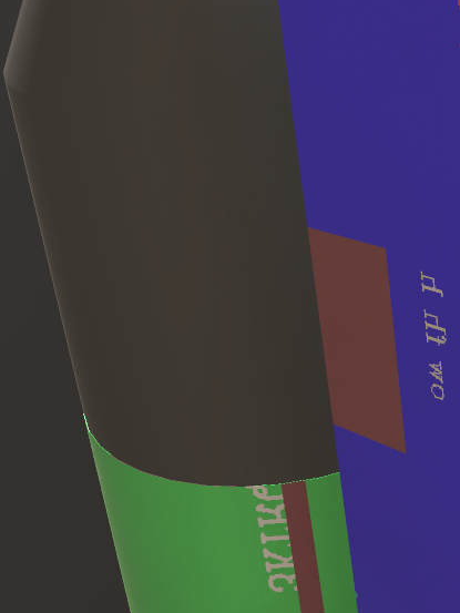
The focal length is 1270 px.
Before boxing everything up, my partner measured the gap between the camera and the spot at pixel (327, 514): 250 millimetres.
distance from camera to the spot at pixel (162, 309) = 234 millimetres
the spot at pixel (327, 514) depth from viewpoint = 250 millimetres
